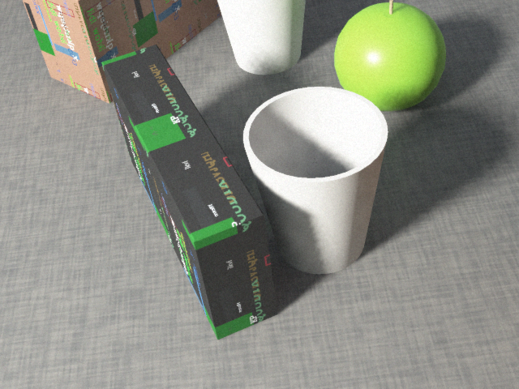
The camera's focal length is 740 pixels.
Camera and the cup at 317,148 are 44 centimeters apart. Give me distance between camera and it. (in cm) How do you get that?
Distance = 44.0 cm (your figure)
Answer: 44.0 cm
